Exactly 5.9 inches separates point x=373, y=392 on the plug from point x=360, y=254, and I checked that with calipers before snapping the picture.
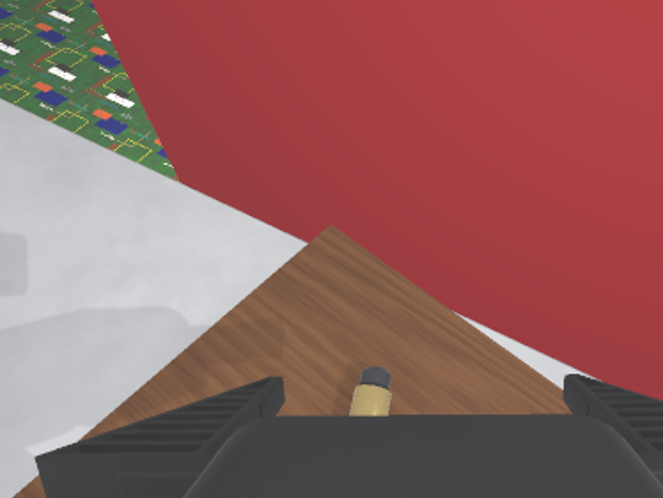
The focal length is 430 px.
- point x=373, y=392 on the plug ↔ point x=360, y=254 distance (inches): 5.9
